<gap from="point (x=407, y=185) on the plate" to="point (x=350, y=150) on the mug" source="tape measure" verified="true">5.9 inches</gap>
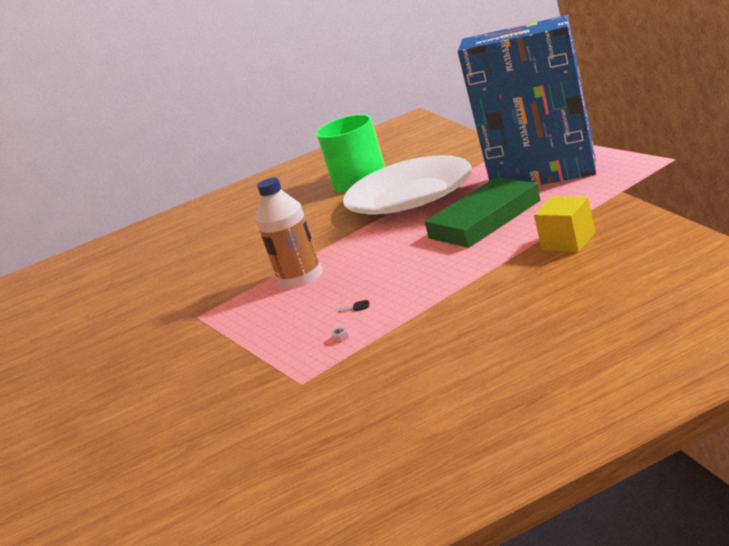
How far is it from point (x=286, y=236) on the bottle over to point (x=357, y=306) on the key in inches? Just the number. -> 8.1
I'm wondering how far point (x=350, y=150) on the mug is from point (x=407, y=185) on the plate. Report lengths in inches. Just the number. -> 5.9
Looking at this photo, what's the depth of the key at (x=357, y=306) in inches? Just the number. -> 69.5
